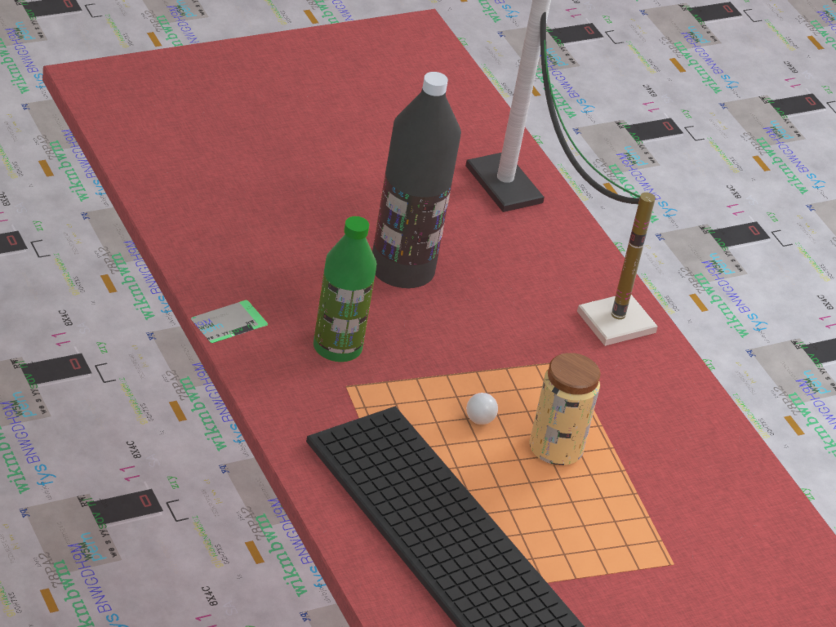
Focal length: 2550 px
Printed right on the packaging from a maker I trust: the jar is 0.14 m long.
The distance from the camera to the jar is 3 m.
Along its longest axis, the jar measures 0.14 m.
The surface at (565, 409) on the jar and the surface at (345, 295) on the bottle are 0.31 m apart.
